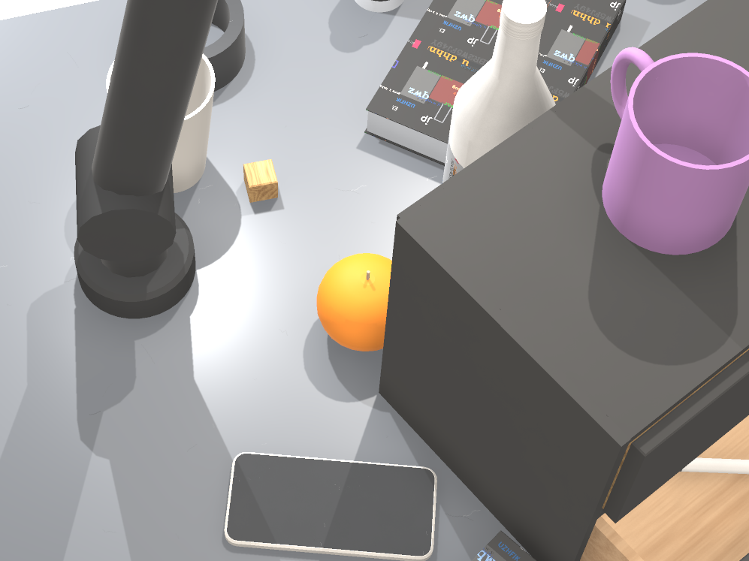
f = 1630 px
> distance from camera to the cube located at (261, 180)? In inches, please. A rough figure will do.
Approx. 53 inches
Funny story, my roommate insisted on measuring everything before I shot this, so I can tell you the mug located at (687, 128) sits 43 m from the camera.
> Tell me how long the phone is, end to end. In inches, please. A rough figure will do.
Approx. 6 inches
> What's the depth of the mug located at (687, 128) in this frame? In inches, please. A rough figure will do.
I think there's been a mix-up: it looks like 43 inches, not 43 m.
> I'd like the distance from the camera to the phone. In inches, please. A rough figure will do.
Approx. 48 inches
